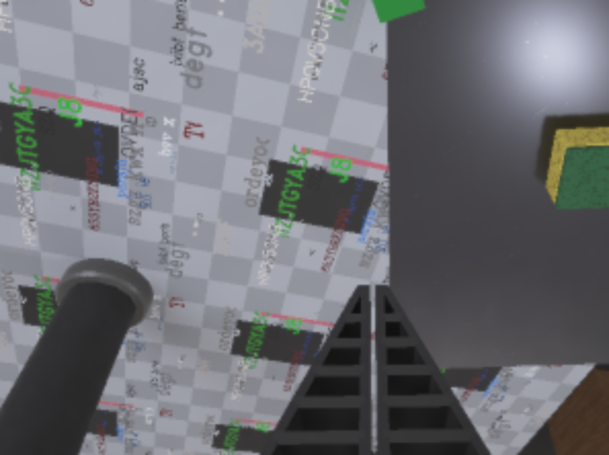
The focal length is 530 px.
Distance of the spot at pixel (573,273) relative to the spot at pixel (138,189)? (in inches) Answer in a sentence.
The direct distance between the spot at pixel (138,189) and the spot at pixel (573,273) works out to 17.1 inches.

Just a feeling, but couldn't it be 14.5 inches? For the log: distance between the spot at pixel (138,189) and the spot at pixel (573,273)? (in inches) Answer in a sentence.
Measured point to point, the spot at pixel (138,189) and the spot at pixel (573,273) are 17.1 inches apart.

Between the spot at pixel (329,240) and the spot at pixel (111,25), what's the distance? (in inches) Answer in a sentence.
The vector from the spot at pixel (329,240) to the spot at pixel (111,25) has a length of 10.4 inches.

